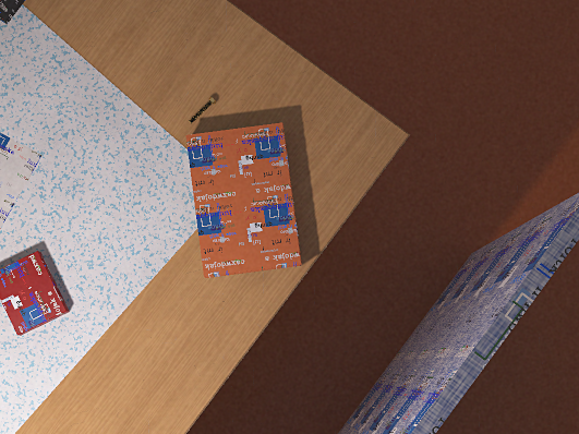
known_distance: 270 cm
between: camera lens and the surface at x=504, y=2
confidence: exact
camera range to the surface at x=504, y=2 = 270 cm
